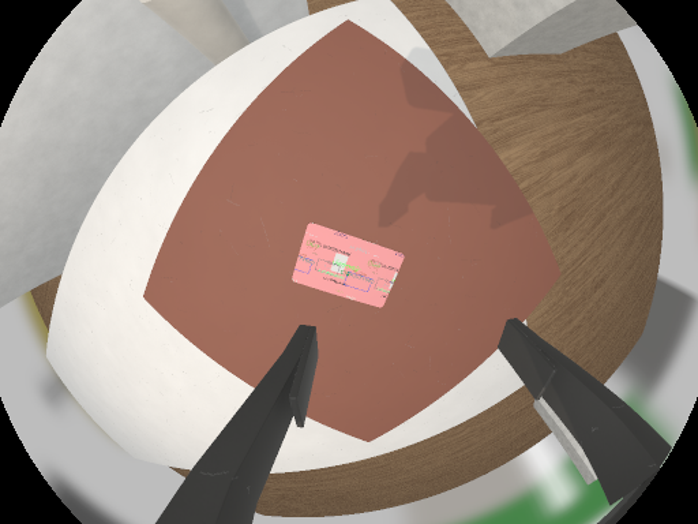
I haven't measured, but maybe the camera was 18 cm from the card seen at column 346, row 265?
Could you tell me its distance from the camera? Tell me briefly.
Roughly 19.7 cm from the viewpoint.
